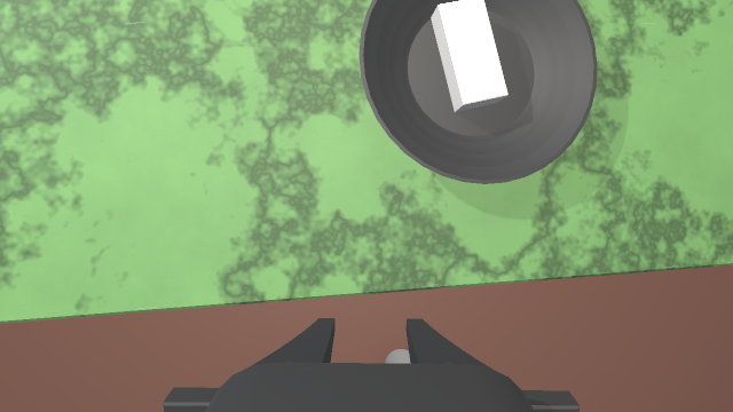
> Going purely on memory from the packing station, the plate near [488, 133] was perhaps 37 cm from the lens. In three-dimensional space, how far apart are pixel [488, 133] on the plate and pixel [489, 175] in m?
0.04 m.
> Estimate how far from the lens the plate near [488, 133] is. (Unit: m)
0.318 m.
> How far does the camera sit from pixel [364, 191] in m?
0.308 m.
